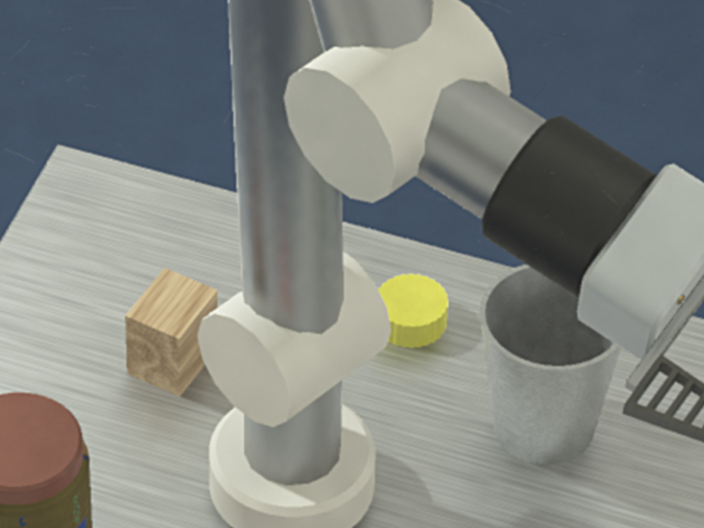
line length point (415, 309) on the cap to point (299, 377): 0.22 m
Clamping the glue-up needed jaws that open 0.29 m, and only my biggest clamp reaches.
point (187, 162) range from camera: 3.59 m
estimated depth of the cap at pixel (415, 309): 2.25 m
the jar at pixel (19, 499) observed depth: 2.04 m
